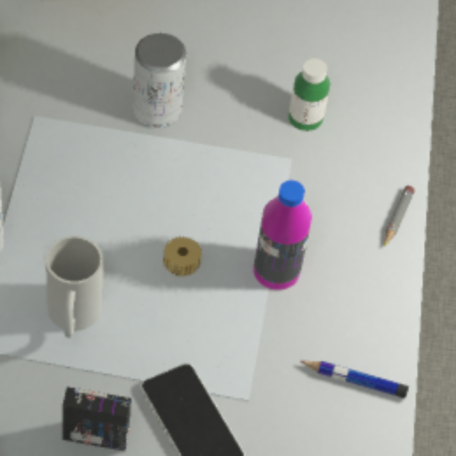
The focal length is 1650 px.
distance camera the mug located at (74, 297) around 6.4 feet
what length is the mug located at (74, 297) around 0.4 feet
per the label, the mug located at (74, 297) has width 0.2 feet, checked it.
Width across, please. 0.2 feet
